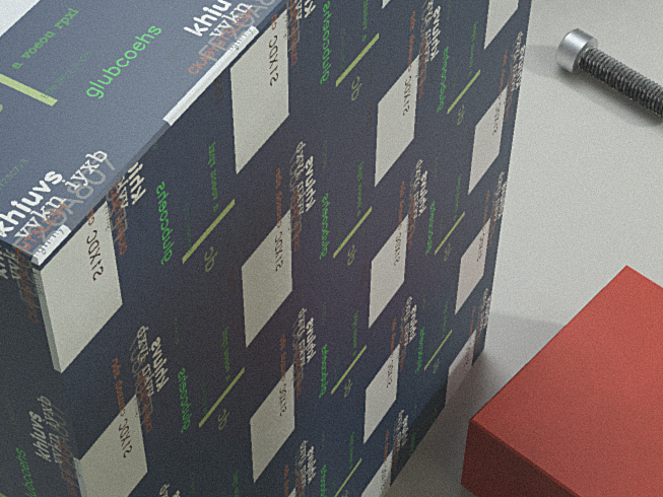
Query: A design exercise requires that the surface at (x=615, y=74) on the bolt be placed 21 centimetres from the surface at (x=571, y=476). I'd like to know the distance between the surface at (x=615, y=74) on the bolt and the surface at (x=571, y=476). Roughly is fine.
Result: 23 centimetres.
